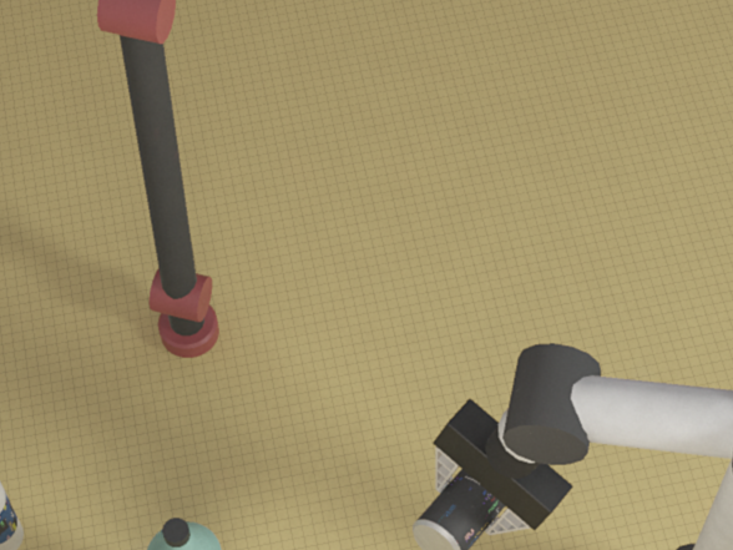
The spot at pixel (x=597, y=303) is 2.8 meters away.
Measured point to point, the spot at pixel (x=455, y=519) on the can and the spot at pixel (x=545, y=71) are 1.06 meters apart.
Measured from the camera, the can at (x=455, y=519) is 2.22 meters away.
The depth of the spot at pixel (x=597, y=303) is 2.8 meters.
